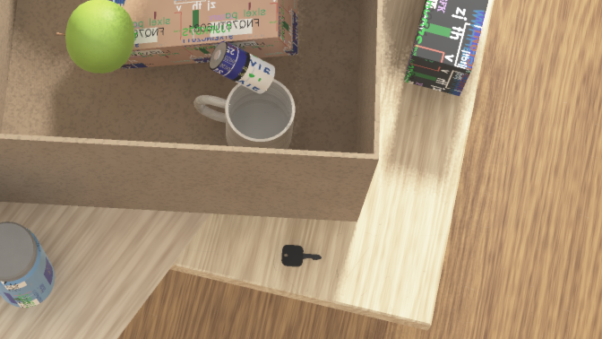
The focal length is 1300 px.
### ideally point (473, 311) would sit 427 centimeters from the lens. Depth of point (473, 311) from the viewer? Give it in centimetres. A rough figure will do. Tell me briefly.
Roughly 226 centimeters from the viewpoint.

